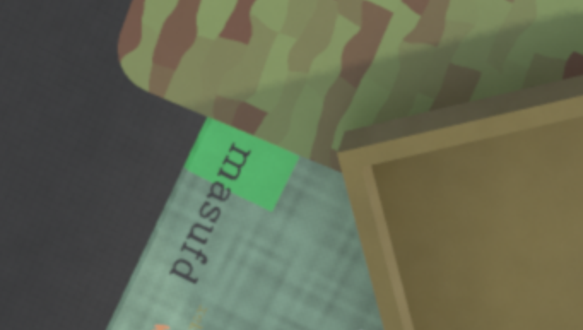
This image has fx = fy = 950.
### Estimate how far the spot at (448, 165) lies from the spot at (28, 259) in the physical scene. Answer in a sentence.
Measured in 3D, the distance from the spot at (28, 259) to the spot at (448, 165) is 41.2 in.

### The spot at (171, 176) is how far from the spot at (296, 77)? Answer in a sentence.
Between the spot at (296, 77) and the spot at (171, 176), the distance is 36 in.

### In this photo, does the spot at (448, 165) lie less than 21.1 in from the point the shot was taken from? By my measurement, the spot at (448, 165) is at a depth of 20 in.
Yes.

